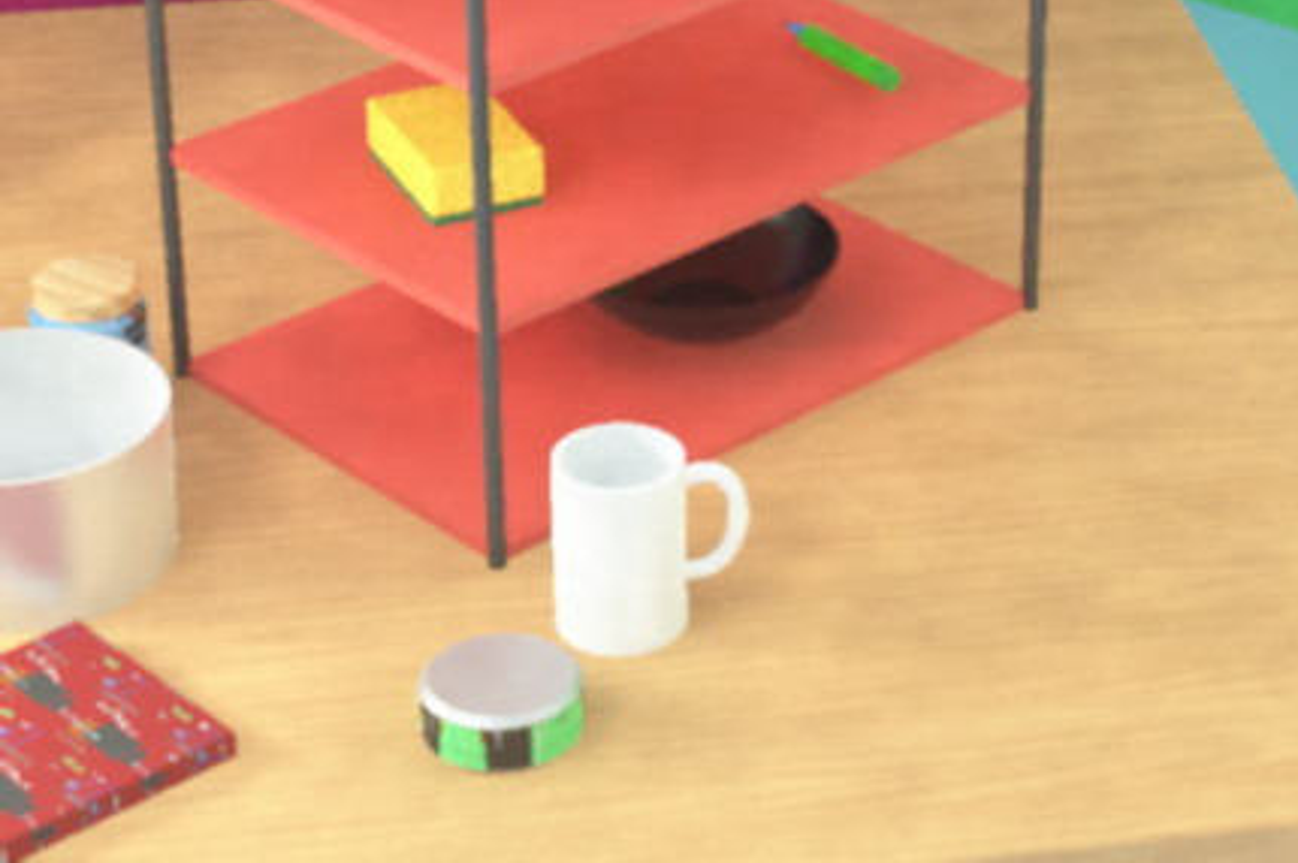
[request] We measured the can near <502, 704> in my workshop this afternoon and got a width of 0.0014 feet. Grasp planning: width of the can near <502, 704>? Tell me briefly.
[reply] 0.0014 feet can't be right. It looks like about 0.3 feet.
